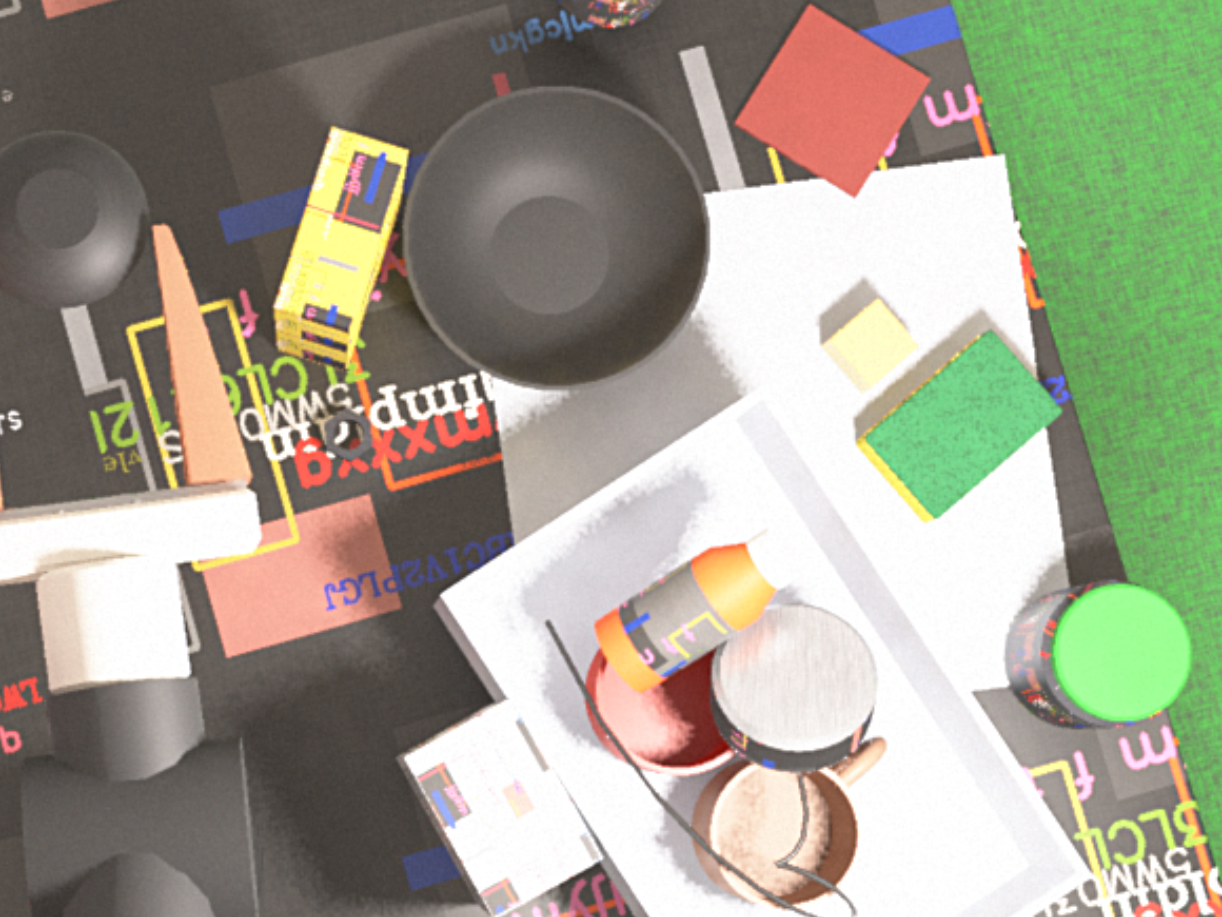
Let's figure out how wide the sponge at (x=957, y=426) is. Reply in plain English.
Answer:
Probably around 0.06 m.
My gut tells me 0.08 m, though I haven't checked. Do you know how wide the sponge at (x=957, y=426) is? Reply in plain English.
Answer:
The sponge at (x=957, y=426): about 0.06 m.
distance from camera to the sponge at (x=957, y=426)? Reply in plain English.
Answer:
Looks like 1.78 m.
